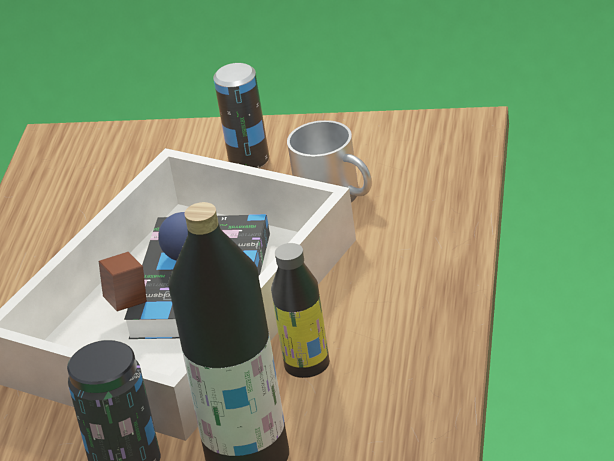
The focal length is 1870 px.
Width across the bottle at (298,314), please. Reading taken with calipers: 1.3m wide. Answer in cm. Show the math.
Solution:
1.3m can't be right, so I'll go by the picture.
Distance from the camera ≈ 199.5 cm
Endpoints: (275, 314), (321, 306)
Size in pixels = √((321 - 275)² + (314 - 306)²) = 47 px
Actual size = distance from the camera · size in pixels / focal length = 199.5 · 47 / 1870 = 5.0 cm
